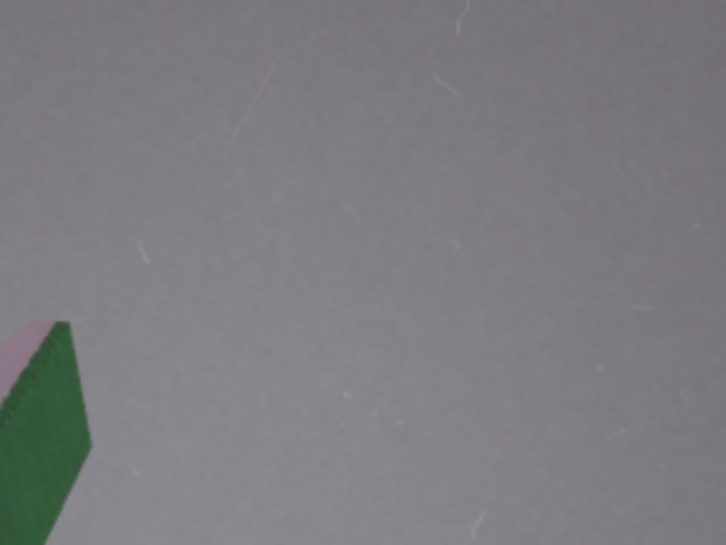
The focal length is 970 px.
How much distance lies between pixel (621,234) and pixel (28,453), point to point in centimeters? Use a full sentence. The distance from pixel (621,234) to pixel (28,453) is 28.8 cm.
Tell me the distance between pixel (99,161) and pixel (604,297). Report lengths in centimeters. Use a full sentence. As the crow flies, pixel (99,161) to pixel (604,297) is 19.4 cm.
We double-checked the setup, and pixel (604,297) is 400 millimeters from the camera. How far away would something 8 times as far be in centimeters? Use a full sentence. That would be 320 cm.
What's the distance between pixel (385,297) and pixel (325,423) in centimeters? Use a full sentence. Measured in 3D, the distance from pixel (385,297) to pixel (325,423) is 7.2 cm.
